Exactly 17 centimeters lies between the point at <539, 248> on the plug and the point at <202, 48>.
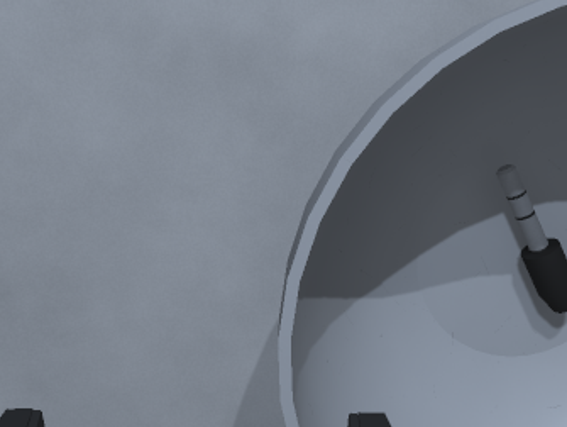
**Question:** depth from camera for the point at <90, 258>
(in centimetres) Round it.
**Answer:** Depth: 34 centimeters.

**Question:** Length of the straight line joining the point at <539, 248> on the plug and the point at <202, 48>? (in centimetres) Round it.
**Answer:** You said it's 17 centimeters.

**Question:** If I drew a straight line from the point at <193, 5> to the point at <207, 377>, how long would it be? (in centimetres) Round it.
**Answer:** I get 17 centimeters.

